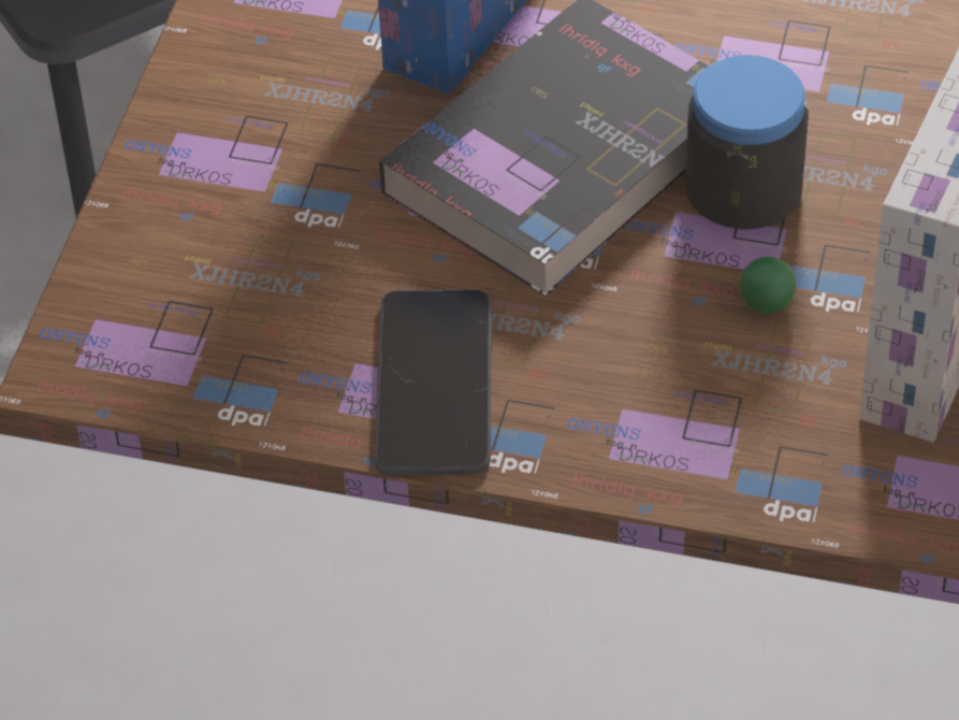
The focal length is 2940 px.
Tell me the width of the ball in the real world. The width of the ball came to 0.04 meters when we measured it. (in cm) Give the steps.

Real size = 4.0 cm (from the question)
So the width is 4.0 cm.
